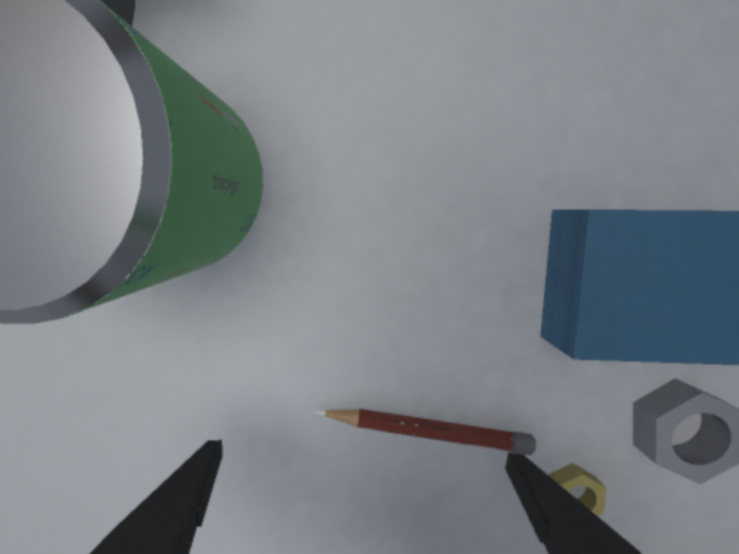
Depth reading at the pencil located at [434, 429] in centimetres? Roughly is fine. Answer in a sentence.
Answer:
The camera sees the pencil located at [434, 429] at a depth of 21 cm.
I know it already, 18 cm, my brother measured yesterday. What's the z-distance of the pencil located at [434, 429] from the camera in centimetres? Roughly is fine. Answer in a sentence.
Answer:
The distance from the camera to the pencil located at [434, 429] is 18 cm.
